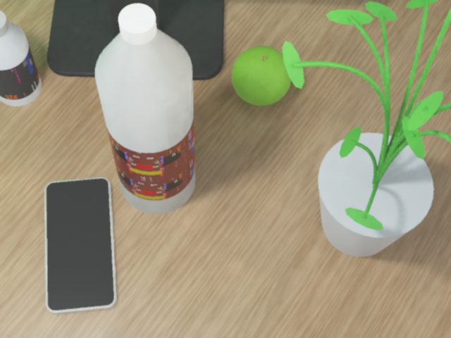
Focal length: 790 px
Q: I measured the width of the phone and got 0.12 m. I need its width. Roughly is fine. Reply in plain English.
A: 0.12 m wide.
